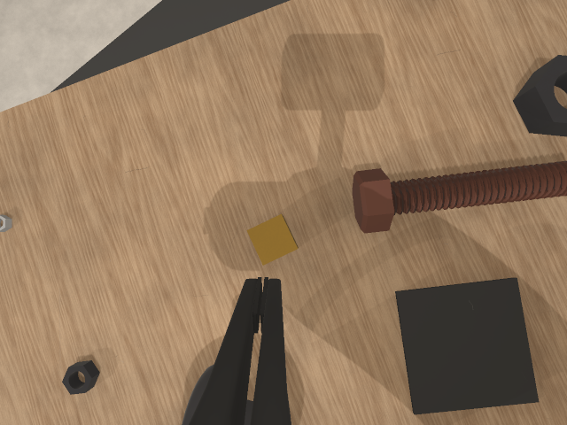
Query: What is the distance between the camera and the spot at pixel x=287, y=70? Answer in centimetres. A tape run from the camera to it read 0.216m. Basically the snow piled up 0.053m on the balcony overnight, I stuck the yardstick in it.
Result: 21.6 cm
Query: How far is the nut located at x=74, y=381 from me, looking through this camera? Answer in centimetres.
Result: 20.6 cm
